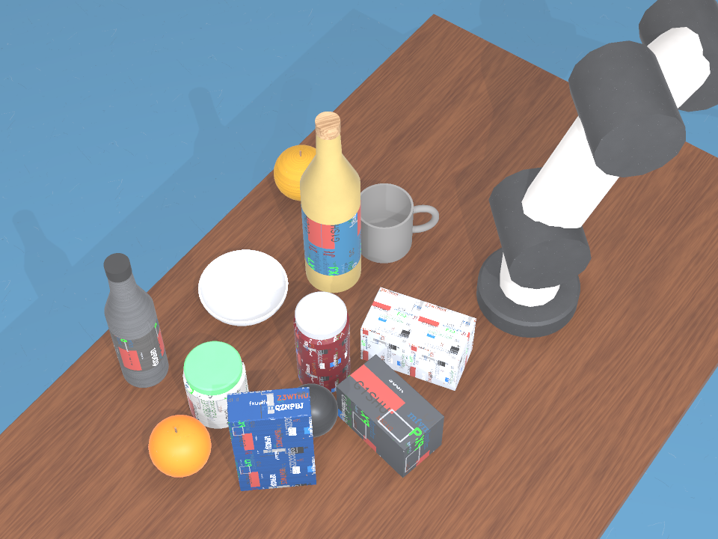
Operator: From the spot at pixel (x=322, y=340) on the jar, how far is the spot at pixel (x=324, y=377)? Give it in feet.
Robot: 0.3
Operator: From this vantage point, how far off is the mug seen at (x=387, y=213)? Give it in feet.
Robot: 5.8
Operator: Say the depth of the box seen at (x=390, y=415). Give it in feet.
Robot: 4.9
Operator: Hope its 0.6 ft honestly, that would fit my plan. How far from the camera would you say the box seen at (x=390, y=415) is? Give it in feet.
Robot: 4.9
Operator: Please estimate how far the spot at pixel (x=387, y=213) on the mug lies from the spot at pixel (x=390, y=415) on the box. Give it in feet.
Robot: 1.2
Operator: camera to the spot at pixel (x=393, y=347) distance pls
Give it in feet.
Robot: 5.2
